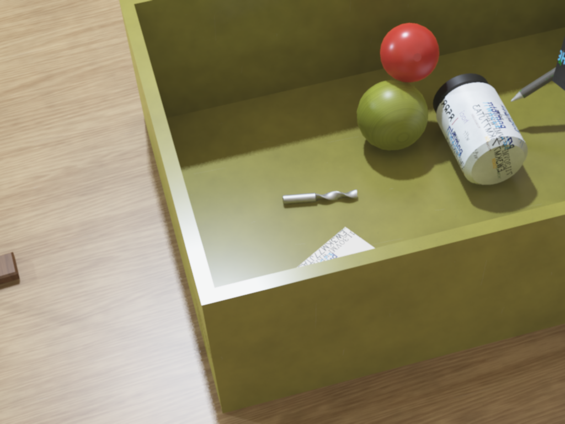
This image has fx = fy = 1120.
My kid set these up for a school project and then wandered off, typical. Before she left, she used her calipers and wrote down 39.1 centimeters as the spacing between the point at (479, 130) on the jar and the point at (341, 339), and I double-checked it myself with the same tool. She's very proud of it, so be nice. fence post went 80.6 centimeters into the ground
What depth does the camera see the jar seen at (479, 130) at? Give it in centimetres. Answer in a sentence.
The jar seen at (479, 130) has a depth from the camera of 154.2 centimeters.
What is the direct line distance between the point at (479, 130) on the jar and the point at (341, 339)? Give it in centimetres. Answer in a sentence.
The distance from the point at (479, 130) on the jar to the point at (341, 339) is 39.1 centimeters.
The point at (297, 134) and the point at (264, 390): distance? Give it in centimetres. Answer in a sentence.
The point at (297, 134) and the point at (264, 390) are 45.8 centimeters apart.
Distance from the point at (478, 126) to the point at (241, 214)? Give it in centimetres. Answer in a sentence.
The distance from the point at (241, 214) to the point at (478, 126) is 35.2 centimeters.
